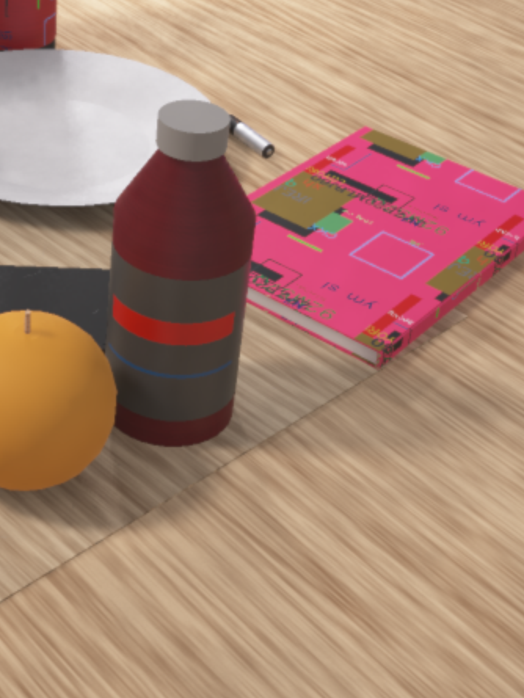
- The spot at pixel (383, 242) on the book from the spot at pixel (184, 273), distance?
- 222 mm
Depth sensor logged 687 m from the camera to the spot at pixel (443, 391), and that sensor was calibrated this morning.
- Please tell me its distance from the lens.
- That 687 m doesn't fit this picture. I'd estimate 687 mm.
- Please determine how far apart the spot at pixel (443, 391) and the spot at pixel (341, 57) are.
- 385 mm
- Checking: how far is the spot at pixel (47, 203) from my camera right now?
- 749 mm
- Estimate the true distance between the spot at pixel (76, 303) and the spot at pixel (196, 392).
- 112 mm
